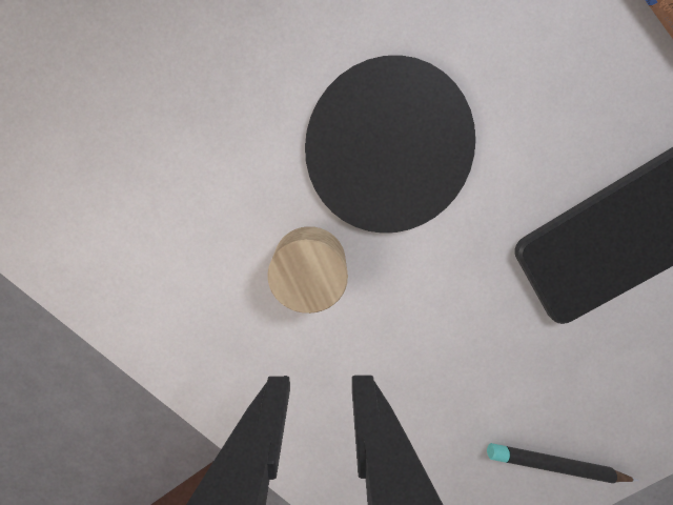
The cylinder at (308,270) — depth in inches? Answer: 8 inches.
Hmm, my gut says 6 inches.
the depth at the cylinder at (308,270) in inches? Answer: 8 inches.
